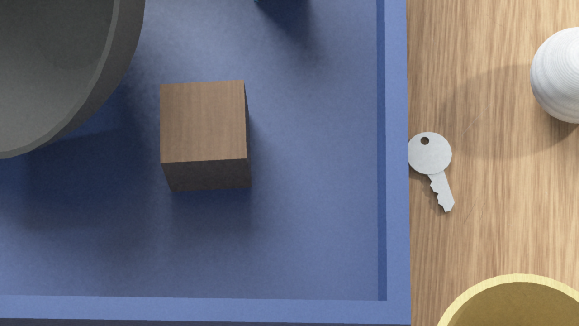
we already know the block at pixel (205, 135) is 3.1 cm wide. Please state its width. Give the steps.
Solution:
Actual span = 3.1 cm, as given
Answer: 3.1 cm
